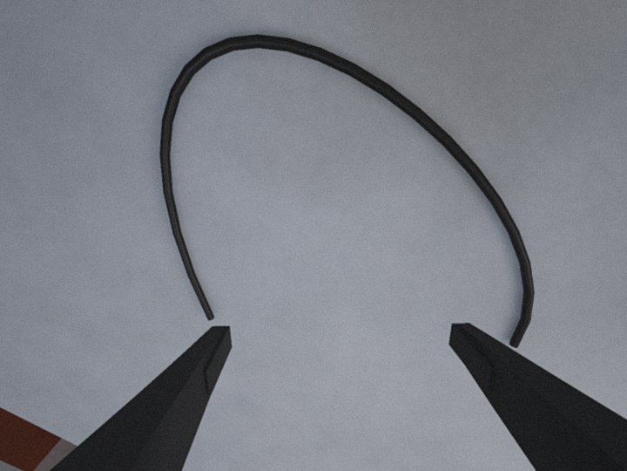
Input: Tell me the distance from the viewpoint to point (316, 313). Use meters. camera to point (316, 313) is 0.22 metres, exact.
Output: 0.22 metres
